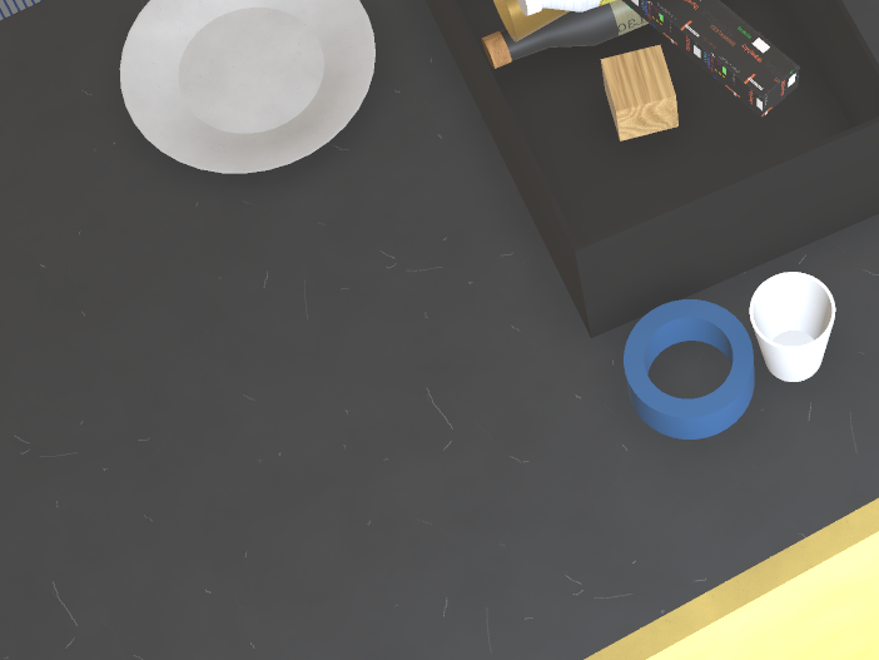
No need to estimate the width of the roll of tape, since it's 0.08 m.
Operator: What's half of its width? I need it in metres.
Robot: 0.04 meters
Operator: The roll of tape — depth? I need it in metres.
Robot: 1.67 meters
